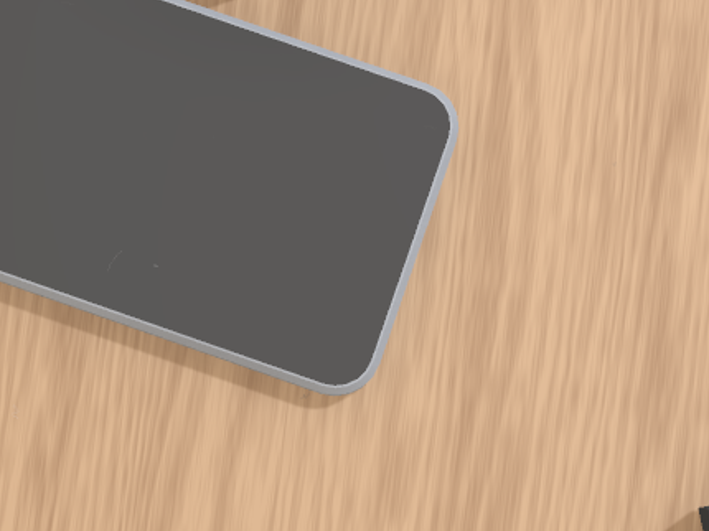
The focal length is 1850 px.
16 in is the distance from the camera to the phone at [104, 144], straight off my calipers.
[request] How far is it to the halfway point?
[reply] 8 in.
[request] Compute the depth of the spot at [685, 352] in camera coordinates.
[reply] 16.3 in.
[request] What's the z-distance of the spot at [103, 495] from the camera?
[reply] 16 in.
